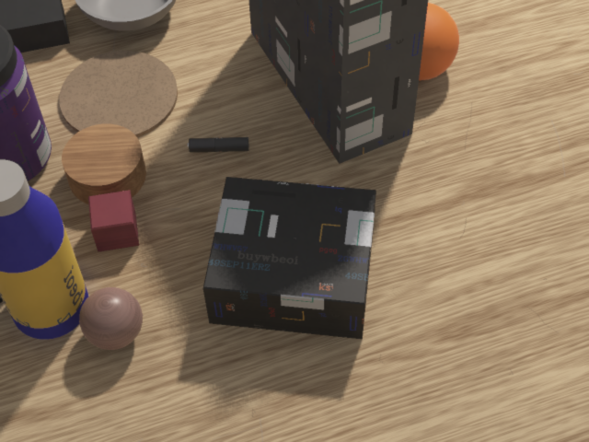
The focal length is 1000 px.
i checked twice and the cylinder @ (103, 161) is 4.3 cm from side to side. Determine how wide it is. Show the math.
Physical size = 4.3 cm (from the question)
There's nothing to calculate: the width is 4.3 cm.
